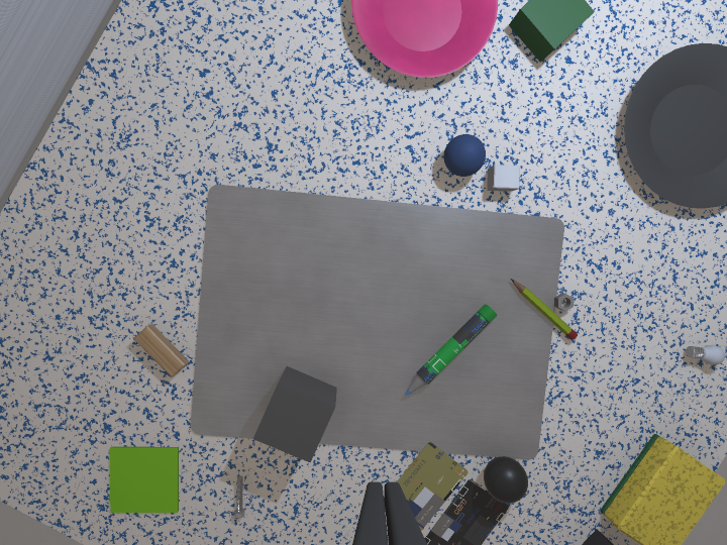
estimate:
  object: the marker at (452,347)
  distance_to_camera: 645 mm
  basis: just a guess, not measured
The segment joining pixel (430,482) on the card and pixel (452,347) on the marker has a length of 149 mm.
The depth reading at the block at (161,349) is 430 mm.
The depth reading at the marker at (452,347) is 437 mm.
